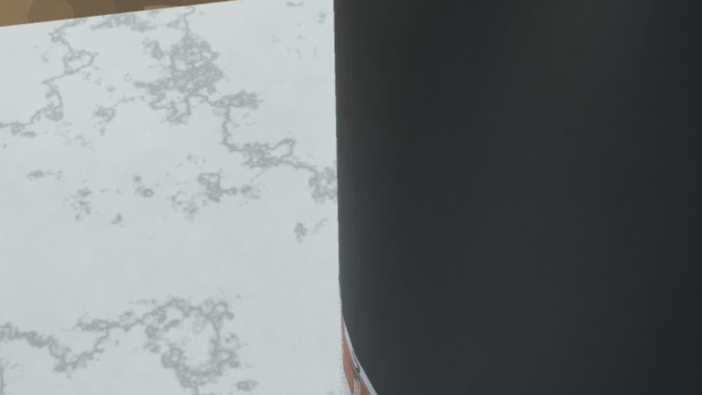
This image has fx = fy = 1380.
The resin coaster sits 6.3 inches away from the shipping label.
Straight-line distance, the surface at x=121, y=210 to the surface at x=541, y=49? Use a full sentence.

Measured in 3D, the distance from the surface at x=121, y=210 to the surface at x=541, y=49 is 12.2 inches.

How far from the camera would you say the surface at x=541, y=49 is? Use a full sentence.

The distance between the lens and the surface at x=541, y=49 is 5.5 inches.

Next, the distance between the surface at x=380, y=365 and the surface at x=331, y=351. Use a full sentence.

A straight line from the surface at x=380, y=365 to the surface at x=331, y=351 would be 7.8 inches long.

